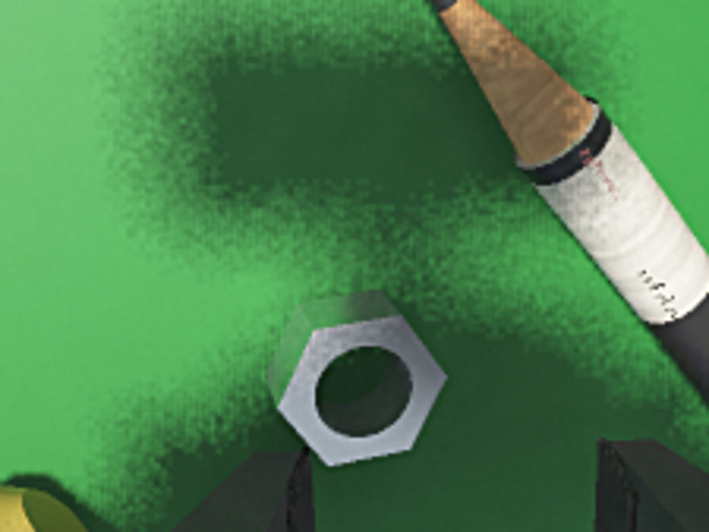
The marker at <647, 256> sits 120 mm from the camera.
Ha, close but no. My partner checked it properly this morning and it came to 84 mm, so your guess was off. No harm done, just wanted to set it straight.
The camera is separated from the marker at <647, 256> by 84 mm.
